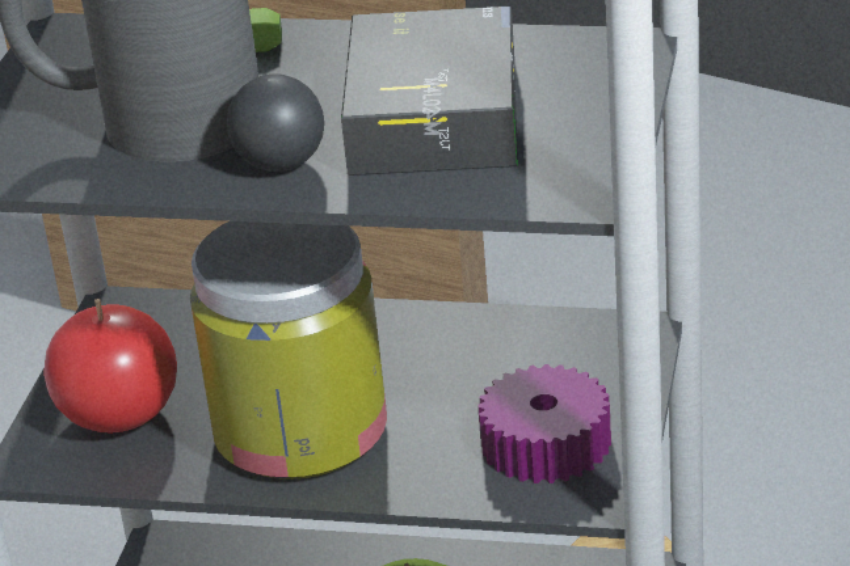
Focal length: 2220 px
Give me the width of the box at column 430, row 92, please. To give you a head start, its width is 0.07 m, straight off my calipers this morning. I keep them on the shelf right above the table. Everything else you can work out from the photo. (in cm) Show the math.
Physical size = 7.0 cm (as stated)
There's nothing to calculate: the width is 7.0 cm.
